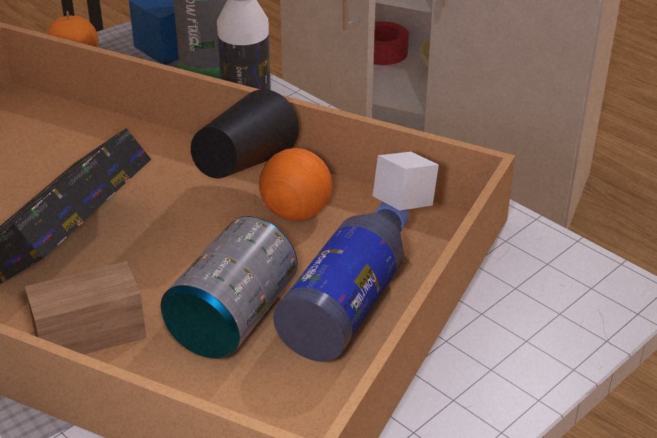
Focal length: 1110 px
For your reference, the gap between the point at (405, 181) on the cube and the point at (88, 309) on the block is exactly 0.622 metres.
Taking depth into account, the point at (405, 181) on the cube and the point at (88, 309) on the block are 0.622 metres apart.
